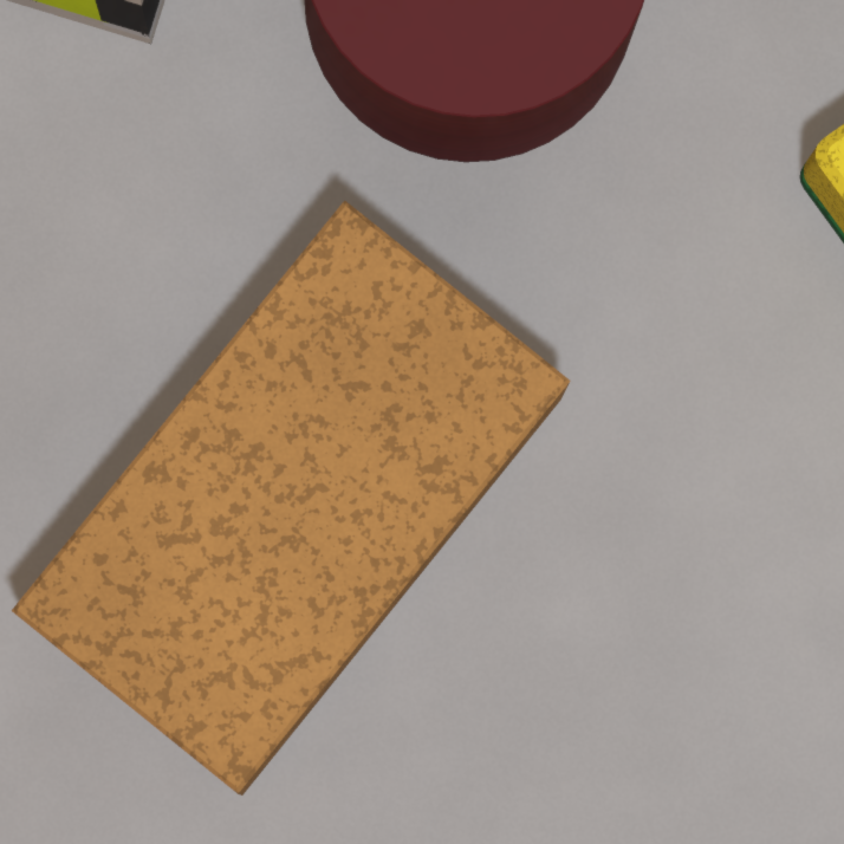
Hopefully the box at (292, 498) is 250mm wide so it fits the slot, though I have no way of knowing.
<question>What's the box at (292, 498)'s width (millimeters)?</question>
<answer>51</answer>
